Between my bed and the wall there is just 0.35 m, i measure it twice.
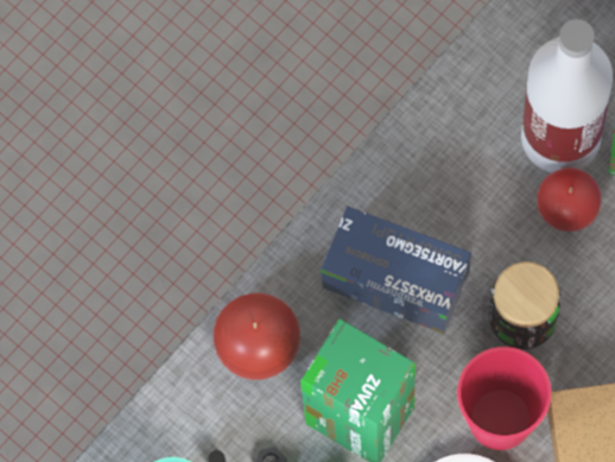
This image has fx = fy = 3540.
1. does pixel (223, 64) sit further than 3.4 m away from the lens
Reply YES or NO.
YES
